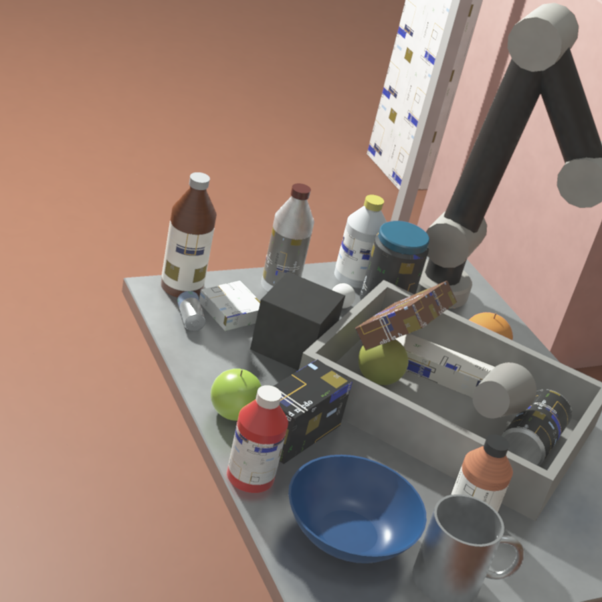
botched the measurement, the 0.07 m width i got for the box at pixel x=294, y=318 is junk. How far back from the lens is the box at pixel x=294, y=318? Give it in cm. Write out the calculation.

True size ~ 10.2 cm
Edges: (260, 305), (323, 333)
Apparent size = sqrt((323 - 260)**2 + (333 - 305)**2) = 69 px
Focal length ~ 1170 px
Distance = focal length * true size / apparent size = 1170 * 10.2 / 69 = 173.0 cm
